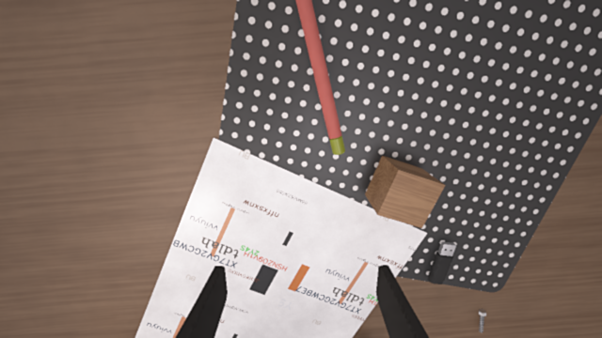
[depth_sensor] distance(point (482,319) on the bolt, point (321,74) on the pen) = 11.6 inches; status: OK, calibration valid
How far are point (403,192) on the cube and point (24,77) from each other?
Straight line: 11.3 inches.
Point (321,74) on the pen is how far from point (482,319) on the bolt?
The stated value is 11.6 inches.
